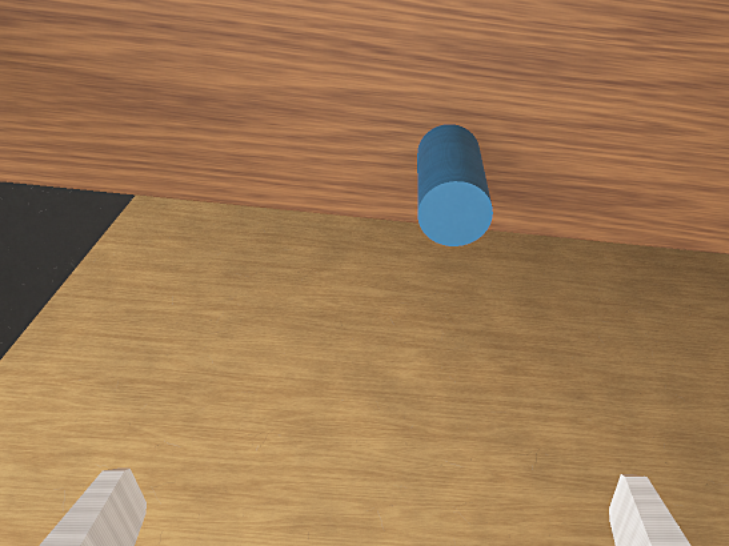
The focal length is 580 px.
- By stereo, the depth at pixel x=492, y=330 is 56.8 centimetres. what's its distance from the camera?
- 56.8 centimetres
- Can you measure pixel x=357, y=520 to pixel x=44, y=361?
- 29.7 centimetres
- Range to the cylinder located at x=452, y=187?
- 19.9 centimetres
